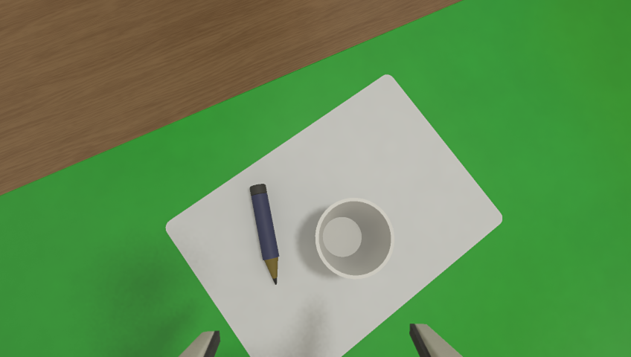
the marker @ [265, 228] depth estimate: 0.335 meters.
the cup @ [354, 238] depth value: 0.354 meters.
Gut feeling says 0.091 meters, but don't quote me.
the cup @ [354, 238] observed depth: 0.354 meters.
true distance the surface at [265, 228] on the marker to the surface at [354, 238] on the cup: 0.098 meters.
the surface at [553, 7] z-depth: 0.43 meters.
